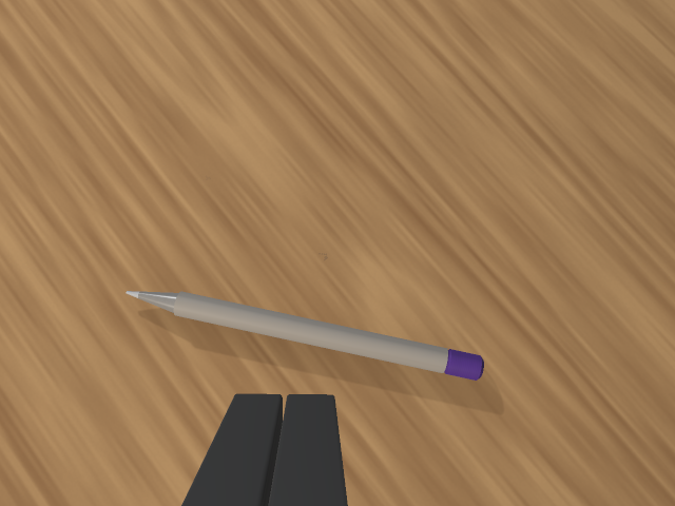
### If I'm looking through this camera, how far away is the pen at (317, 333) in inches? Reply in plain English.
It's roughly 6.3 inches from the lens.

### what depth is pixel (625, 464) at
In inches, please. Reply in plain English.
It's 6.3 inches away.

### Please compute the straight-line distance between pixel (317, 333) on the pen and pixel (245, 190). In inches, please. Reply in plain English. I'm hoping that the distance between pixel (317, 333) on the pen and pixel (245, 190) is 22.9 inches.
Estimated: 2.2 inches.

